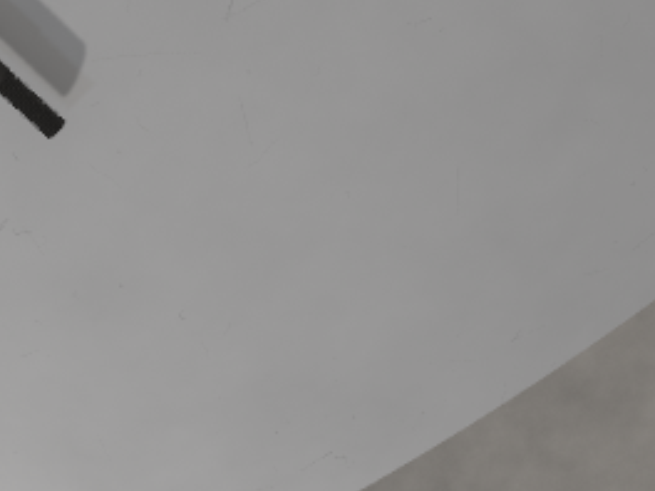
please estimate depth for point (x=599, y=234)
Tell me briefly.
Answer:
It's about 285mm away.
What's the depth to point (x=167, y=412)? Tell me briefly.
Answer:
It's about 293mm away.
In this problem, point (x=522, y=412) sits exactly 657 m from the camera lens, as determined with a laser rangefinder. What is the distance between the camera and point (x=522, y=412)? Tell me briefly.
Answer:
657 m can't be right. It looks like about 657mm.
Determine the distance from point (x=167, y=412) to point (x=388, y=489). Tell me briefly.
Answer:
They're about 458mm apart.
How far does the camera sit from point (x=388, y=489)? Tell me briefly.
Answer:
The depth is 694mm.
